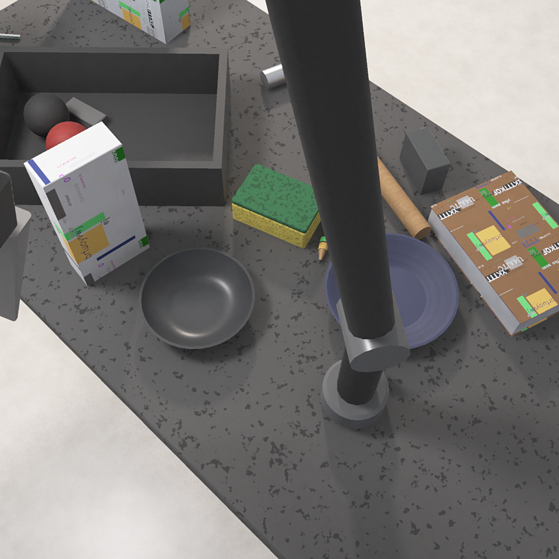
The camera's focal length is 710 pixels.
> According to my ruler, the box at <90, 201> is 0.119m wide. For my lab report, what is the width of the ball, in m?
0.072m wide.
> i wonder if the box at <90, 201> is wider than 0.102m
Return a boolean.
true
